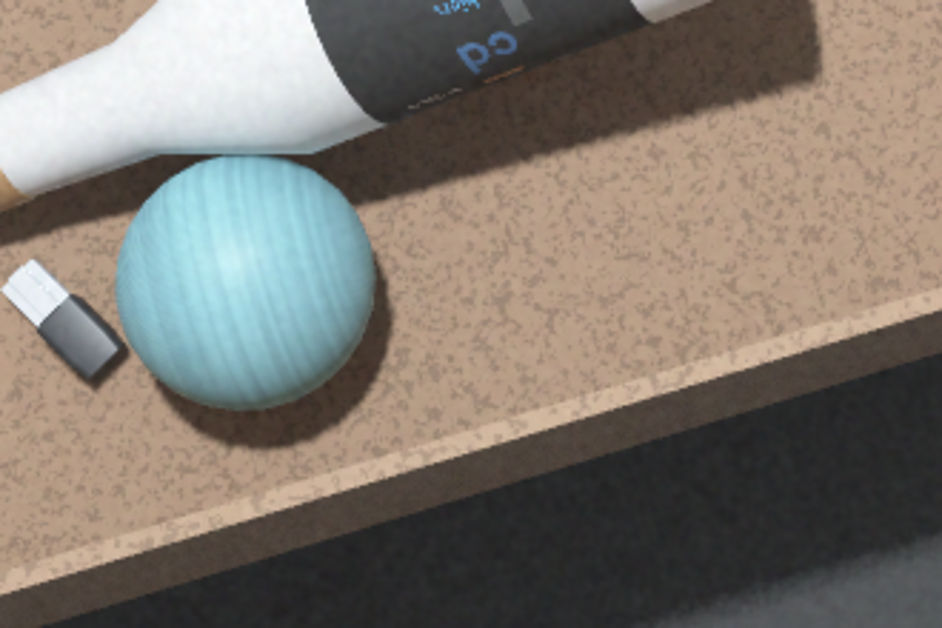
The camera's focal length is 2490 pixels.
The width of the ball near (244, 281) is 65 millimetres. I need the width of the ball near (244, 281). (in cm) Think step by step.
True size: about 6.5 cm (as stated)
There's nothing to calculate: the width is 6.5 cm.
